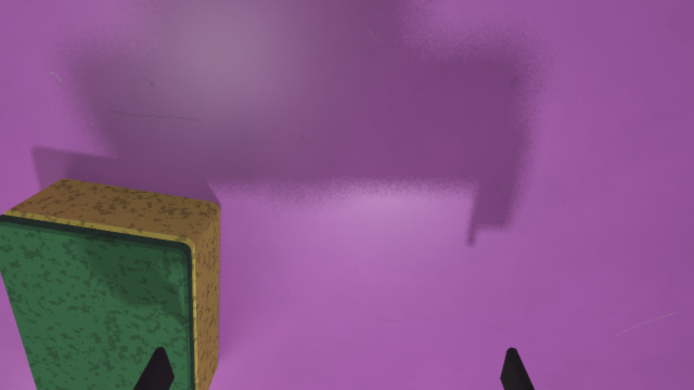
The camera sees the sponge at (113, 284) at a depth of 138 millimetres.
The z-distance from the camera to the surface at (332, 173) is 156 millimetres.
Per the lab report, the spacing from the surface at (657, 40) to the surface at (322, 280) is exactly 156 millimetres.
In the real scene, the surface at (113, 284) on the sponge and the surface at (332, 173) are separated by 89 millimetres, point to point.
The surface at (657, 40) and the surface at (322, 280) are 156 millimetres apart.
